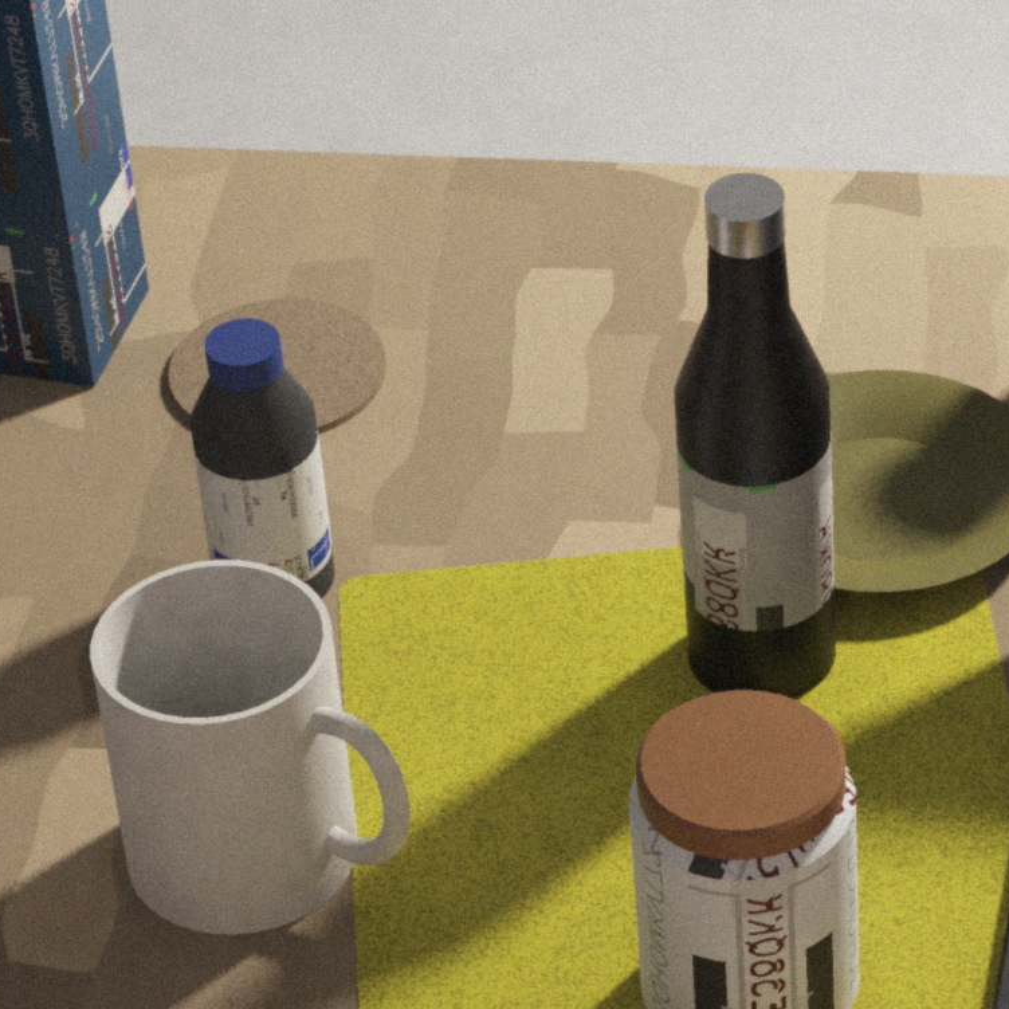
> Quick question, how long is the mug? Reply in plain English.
Along its longest axis, the mug measures 0.5 feet.
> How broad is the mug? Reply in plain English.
The span of the mug from edge to edge is 0.3 feet.
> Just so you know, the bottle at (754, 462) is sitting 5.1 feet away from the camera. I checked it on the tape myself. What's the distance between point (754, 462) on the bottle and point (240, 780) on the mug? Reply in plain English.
The direct distance between point (754, 462) on the bottle and point (240, 780) on the mug works out to 0.7 feet.
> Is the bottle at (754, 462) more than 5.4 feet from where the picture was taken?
nope
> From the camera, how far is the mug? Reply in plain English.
Seen from the camera, the mug lies at a depth of 4.9 feet.
